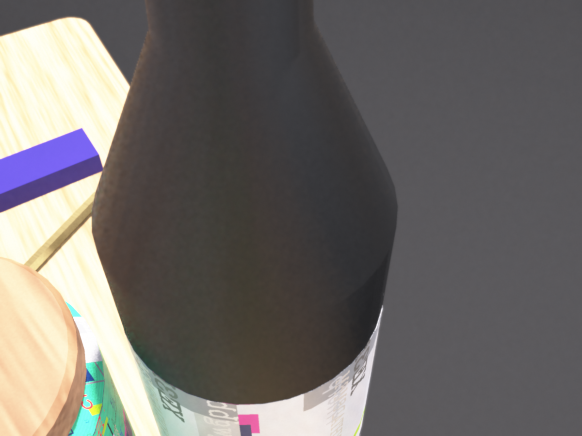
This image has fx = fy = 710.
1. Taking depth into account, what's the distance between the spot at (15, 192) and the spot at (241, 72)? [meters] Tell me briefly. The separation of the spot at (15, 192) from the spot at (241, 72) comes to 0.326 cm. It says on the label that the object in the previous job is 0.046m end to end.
It looks closer to 0.326m, so I'd double-check that 0.326 cm.
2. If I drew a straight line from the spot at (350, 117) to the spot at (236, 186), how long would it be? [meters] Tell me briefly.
Close to 0.031m.
